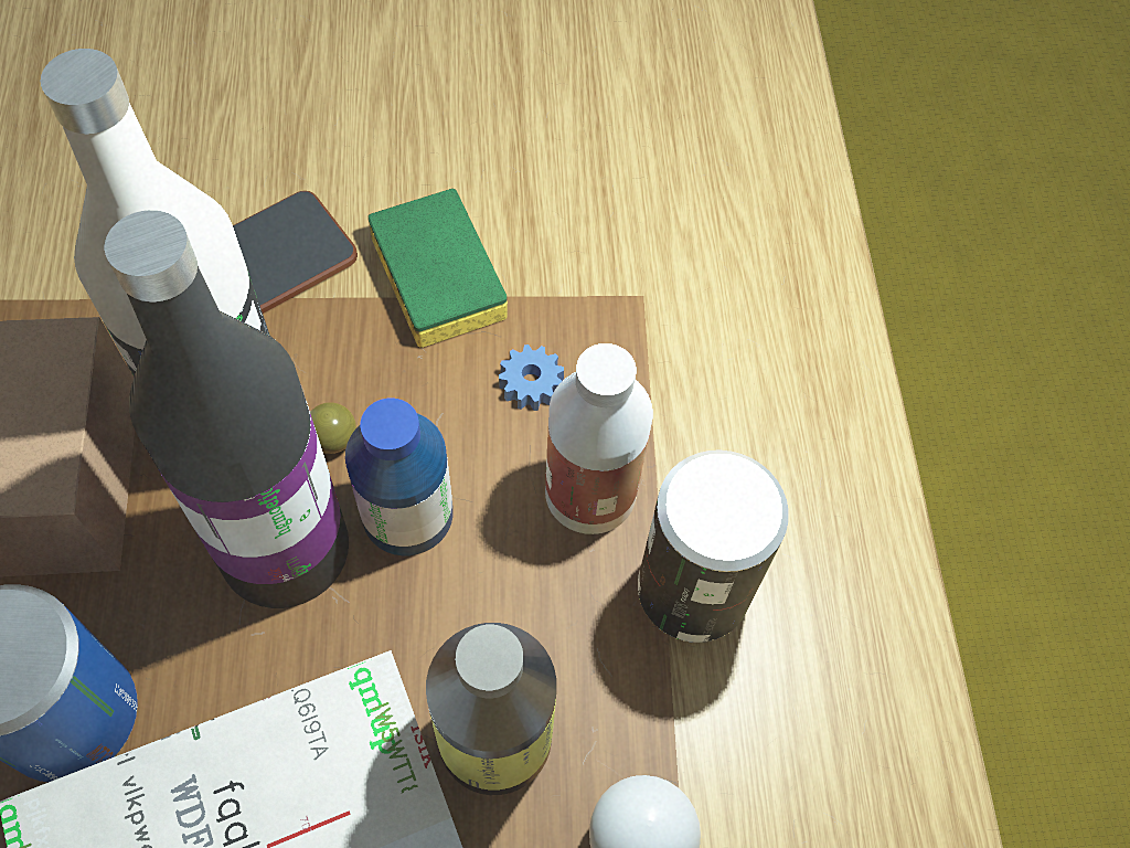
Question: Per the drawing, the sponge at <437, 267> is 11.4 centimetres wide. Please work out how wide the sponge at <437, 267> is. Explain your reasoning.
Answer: True size ~ 11.4 cm (given)
There's nothing to calculate: the width is 11.4 cm.
